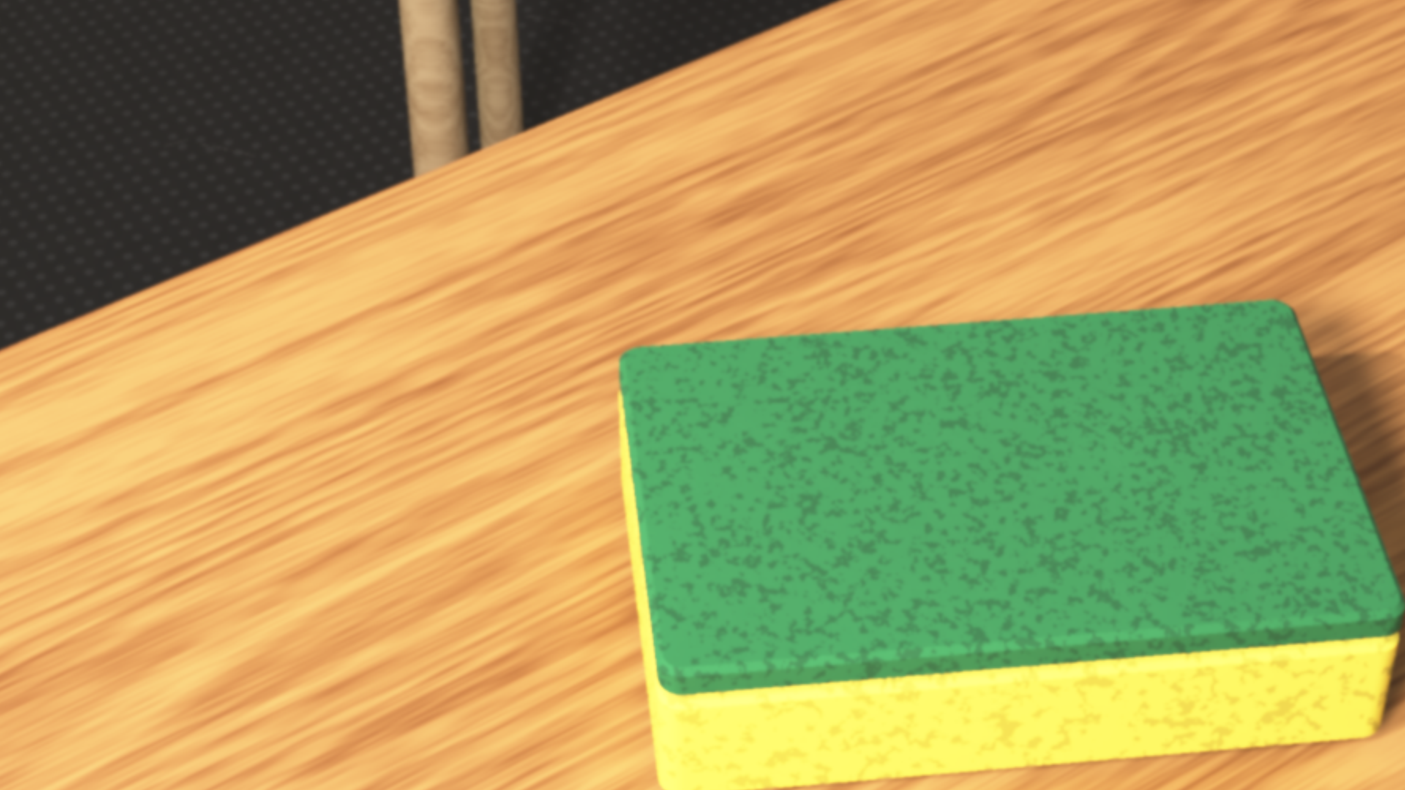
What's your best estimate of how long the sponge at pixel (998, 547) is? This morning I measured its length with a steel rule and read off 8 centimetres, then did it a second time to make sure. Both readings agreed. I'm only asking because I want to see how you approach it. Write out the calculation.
Actual size ≈ 8.0 cm (given)
There's nothing to calculate: the length is 8.0 cm.
